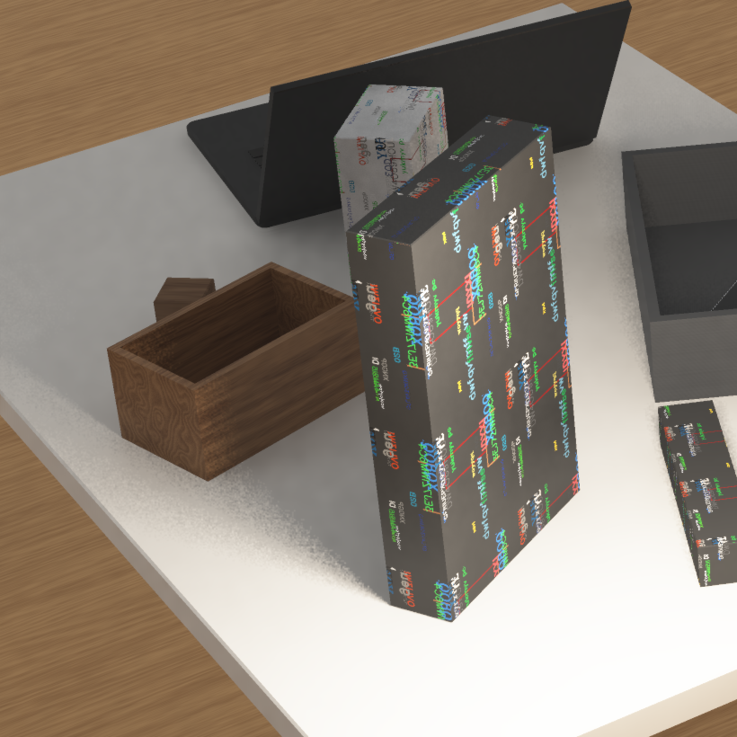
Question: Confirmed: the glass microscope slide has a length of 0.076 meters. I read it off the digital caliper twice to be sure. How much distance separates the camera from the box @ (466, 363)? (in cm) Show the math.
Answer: Real size ≈ 33.0 cm
Opposite edges: (445, 149), (481, 592)
Size in the image = √((481 − 445)² + (592 − 149)²) = 444 px
Focal length ≈ 3100 px
Distance = focal length × real size ÷ size in the image = 3100 × 33.0 ÷ 444 = 230.4 cm
